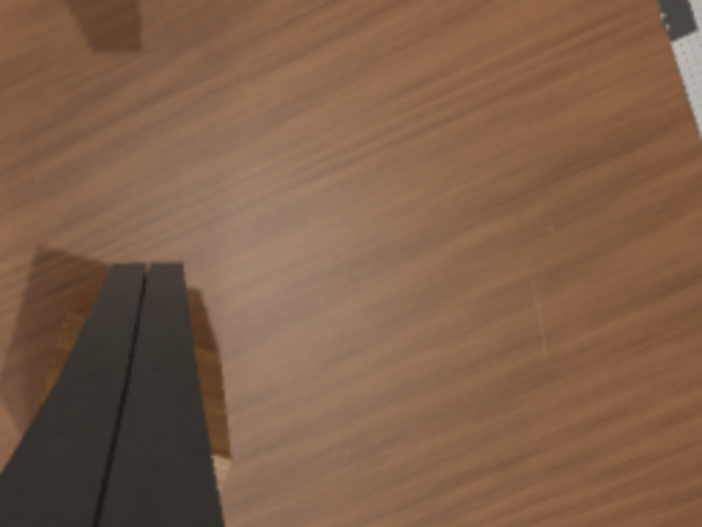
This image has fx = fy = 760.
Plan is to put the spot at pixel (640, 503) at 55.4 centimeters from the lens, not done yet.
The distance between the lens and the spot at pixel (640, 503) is 29.1 centimeters.
